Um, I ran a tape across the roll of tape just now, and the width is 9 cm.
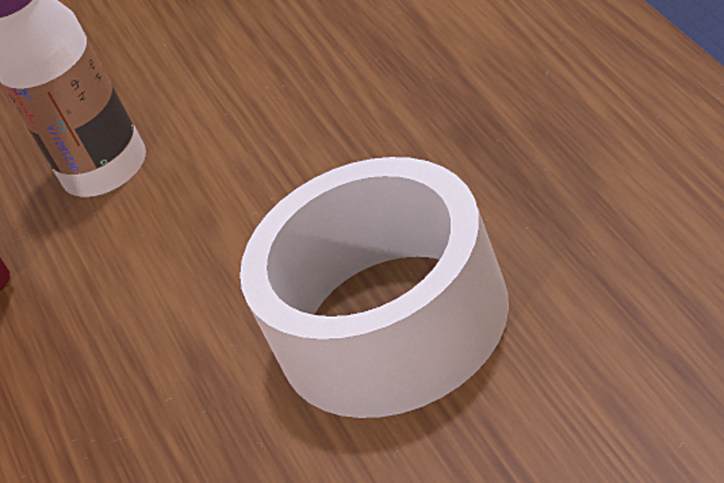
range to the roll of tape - 67 cm.
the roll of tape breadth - 9 cm.
